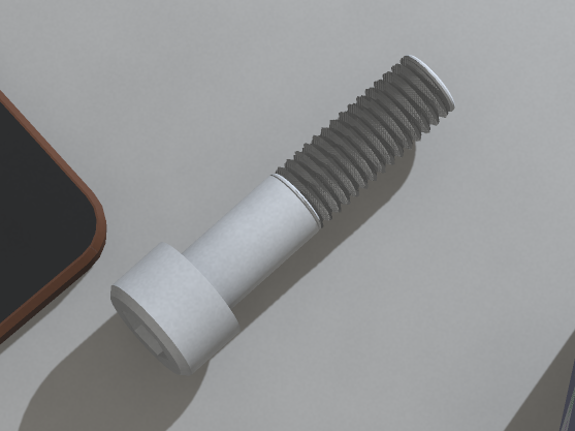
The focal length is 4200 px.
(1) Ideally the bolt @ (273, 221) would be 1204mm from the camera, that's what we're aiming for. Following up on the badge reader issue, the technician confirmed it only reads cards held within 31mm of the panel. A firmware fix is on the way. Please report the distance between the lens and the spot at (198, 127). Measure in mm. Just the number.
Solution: 894
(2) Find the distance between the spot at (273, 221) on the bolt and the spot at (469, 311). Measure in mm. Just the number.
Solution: 48
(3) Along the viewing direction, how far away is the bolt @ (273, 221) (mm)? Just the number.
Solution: 867
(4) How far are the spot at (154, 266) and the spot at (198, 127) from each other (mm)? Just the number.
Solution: 44
